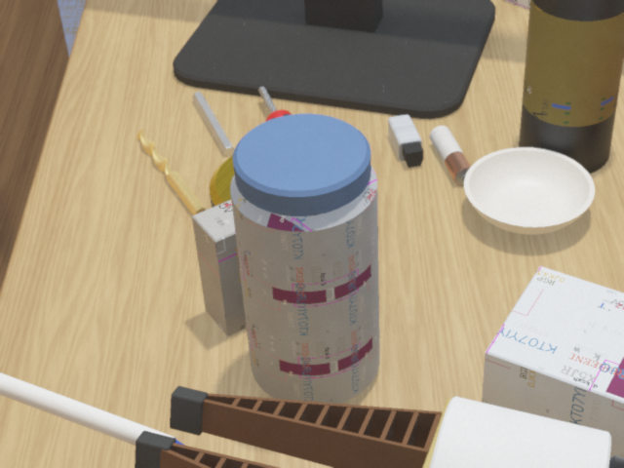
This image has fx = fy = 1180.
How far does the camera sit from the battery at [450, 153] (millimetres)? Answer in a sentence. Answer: The depth at the battery at [450, 153] is 766 millimeters.
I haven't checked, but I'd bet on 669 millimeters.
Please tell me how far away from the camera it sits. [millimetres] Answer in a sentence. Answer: Along the camera's viewing axis, the battery at [450, 153] is 766 millimeters out.
